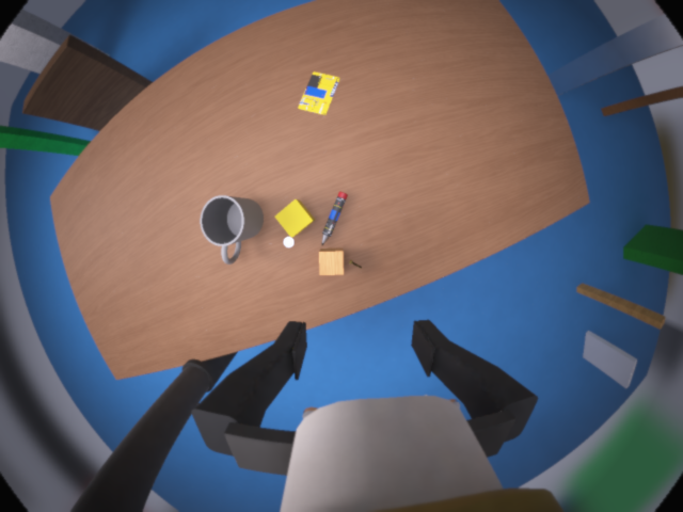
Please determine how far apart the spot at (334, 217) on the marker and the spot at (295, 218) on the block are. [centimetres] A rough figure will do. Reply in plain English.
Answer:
Just about 7 cm.
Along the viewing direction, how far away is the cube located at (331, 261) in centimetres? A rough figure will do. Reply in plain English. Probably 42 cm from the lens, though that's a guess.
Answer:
That's 41 cm.
